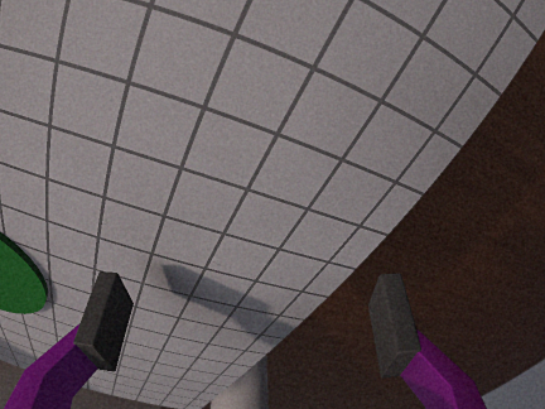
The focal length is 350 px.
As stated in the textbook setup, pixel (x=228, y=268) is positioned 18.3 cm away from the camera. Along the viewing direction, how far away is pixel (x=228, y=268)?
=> 18.3 cm
